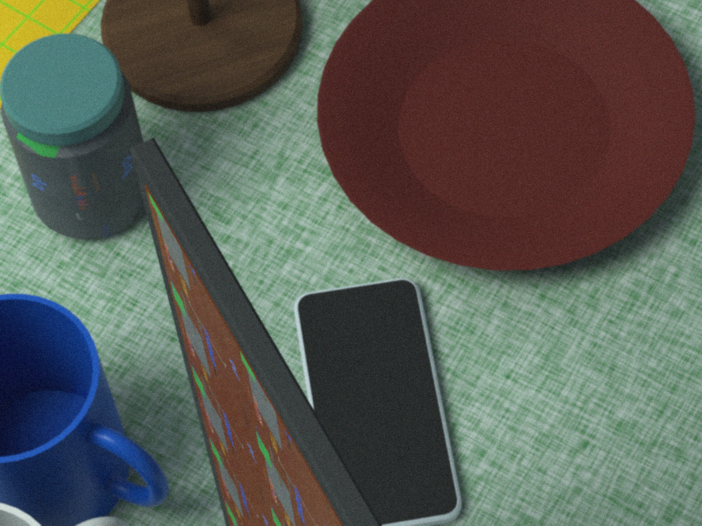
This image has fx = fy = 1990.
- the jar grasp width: 6.6 centimetres
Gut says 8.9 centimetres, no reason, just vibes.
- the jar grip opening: 6.6 centimetres
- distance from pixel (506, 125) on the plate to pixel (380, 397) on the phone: 18.4 centimetres
